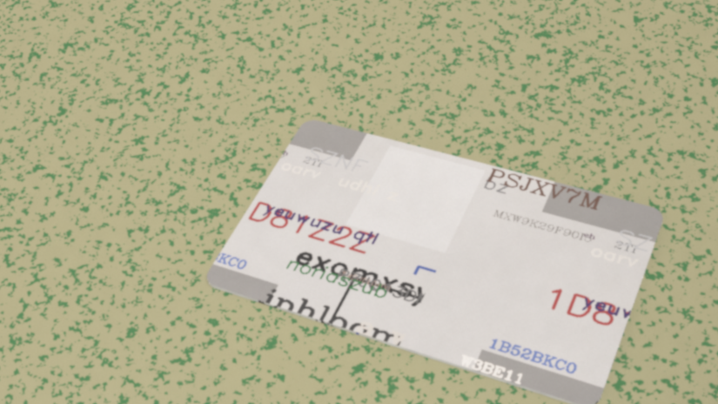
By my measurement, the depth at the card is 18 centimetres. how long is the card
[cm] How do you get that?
Depth = 18.0 cm, as given
Opposite edges: (260, 191), (630, 311)
Apparent size = √((630 - 260)² + (311 - 191)²) = 389 px
Focal length ≈ 1110 px
Actual size = depth · apparent size / focal length = 18.0 · 389 / 1110 = 6.3 cm
